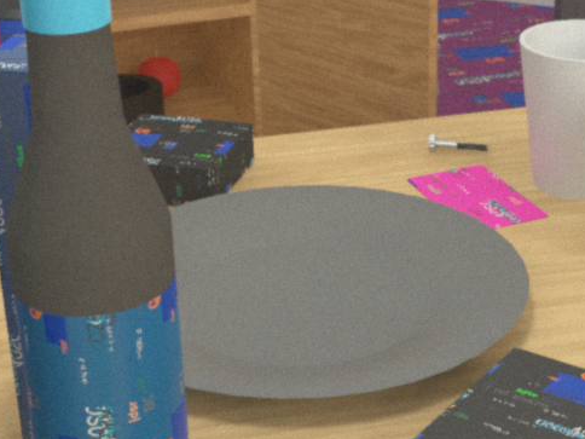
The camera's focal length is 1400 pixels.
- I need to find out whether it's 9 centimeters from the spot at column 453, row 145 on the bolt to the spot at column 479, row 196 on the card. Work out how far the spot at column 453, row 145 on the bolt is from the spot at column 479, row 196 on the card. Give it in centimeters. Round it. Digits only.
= 7
